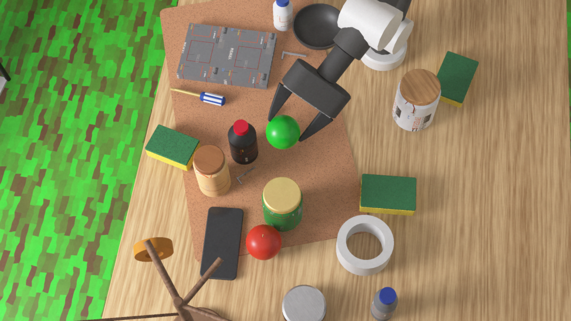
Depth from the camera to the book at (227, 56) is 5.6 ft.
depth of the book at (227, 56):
5.6 ft.
